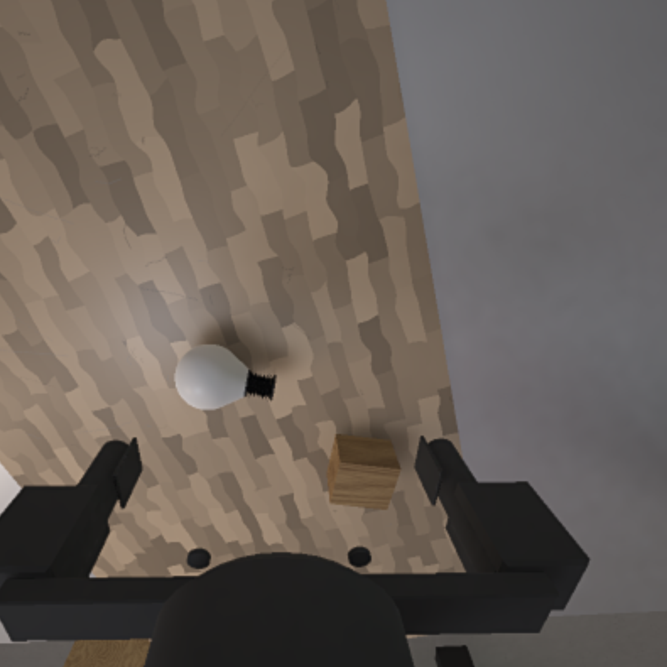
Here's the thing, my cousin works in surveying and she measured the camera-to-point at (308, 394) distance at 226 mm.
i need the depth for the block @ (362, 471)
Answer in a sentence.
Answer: The distance between the lens and the block @ (362, 471) is 221 mm.
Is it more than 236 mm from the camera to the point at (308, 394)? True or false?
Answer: false
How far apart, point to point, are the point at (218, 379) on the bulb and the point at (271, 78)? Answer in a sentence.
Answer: Measured in 3D, the distance from the point at (218, 379) on the bulb to the point at (271, 78) is 141 mm.
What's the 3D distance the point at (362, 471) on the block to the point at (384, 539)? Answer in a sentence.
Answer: The point at (362, 471) on the block and the point at (384, 539) are 102 mm apart.
